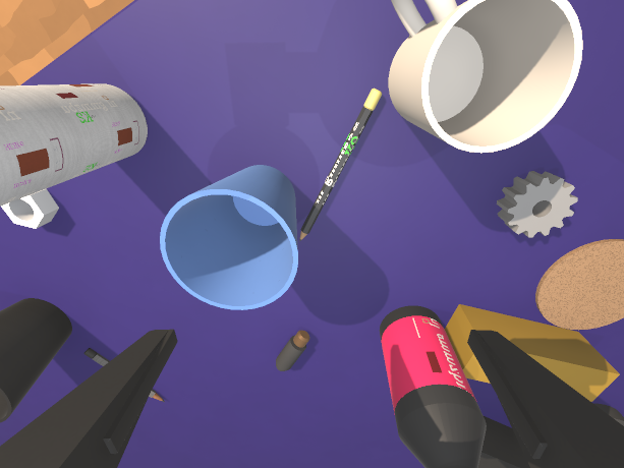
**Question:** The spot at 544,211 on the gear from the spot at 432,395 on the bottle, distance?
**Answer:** Straight line: 0.165 meters.

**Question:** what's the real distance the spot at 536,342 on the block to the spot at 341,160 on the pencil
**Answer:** Just about 0.239 meters.

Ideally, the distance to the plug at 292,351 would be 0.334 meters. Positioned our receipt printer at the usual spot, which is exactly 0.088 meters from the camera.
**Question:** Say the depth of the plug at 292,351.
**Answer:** I'd say 0.319 meters.

